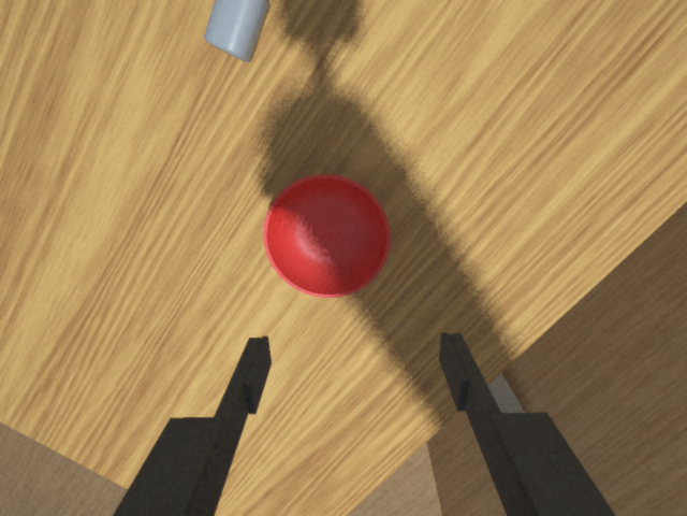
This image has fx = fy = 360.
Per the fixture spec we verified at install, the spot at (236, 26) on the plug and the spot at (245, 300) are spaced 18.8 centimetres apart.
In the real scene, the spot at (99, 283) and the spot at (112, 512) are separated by 185.5 centimetres, point to point.
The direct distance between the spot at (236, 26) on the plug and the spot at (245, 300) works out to 18.8 centimetres.
